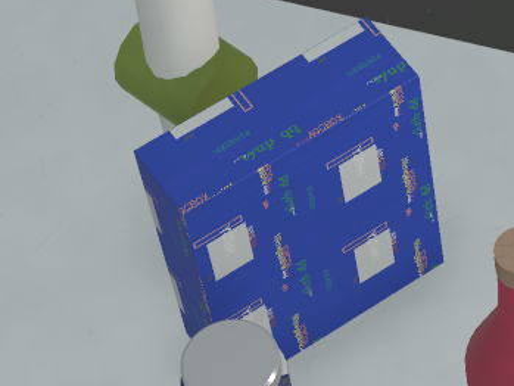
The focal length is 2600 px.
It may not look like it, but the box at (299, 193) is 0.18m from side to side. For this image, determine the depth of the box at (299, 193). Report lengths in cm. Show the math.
True size ≈ 18.0 cm (your figure)
Opposite edges: (171, 277), (426, 130)
Apparent size = √((426 − 171)² + (277 − 130)²) = 294 px
Depth = focal length × true size / apparent size = 2600 × 18.0 / 294 = 159.2 cm
